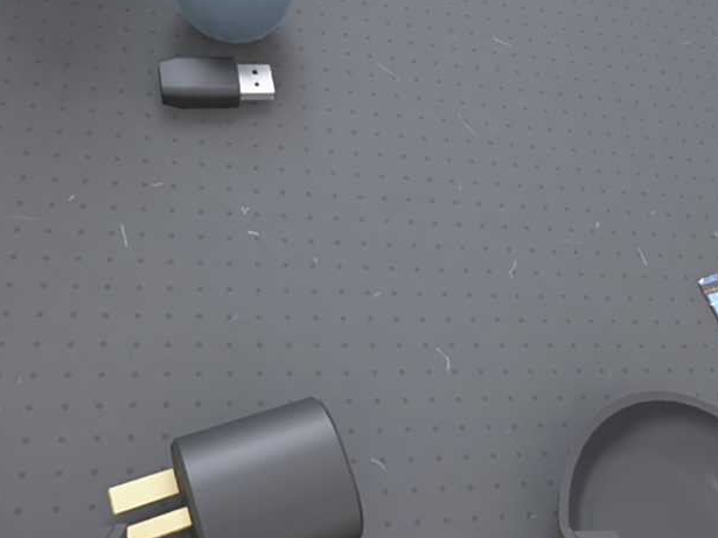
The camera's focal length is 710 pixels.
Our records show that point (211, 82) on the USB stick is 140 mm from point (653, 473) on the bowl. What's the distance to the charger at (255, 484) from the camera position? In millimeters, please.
roughly 119 mm
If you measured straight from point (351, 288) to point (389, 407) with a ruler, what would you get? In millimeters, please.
roughly 29 mm
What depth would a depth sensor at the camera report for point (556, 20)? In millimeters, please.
roughly 223 mm
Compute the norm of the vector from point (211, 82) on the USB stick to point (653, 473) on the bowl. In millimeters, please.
140 mm
